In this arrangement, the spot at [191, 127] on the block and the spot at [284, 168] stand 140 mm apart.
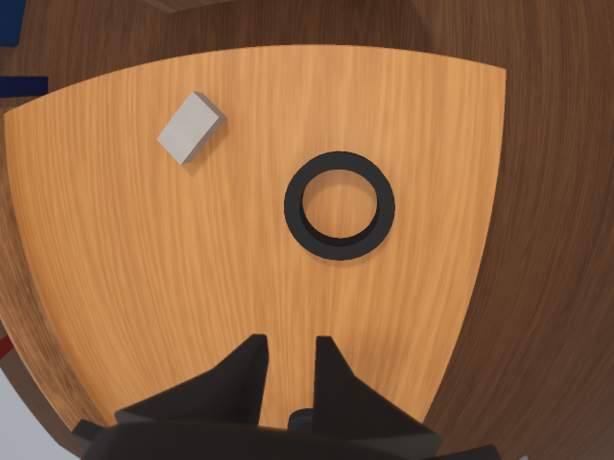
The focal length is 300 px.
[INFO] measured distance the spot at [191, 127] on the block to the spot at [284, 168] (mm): 140
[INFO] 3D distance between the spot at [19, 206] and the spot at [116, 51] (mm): 1072
